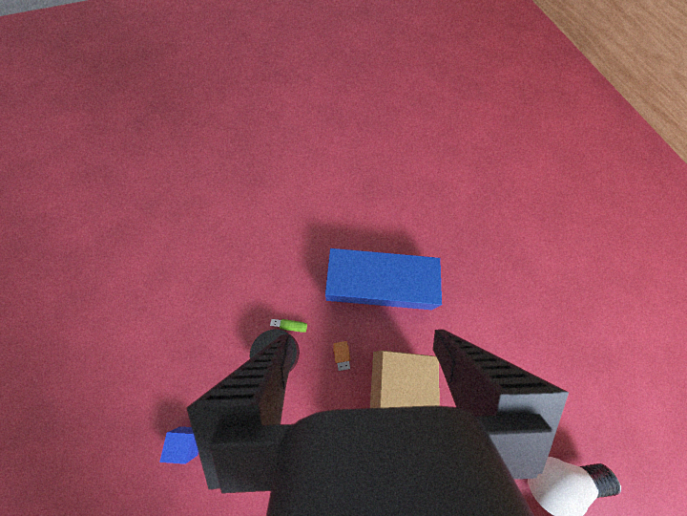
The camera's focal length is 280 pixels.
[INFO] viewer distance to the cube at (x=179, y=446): 280 mm
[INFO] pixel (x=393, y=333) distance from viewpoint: 348 mm
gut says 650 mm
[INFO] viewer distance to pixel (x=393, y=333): 348 mm
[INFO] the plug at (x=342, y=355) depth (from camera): 328 mm
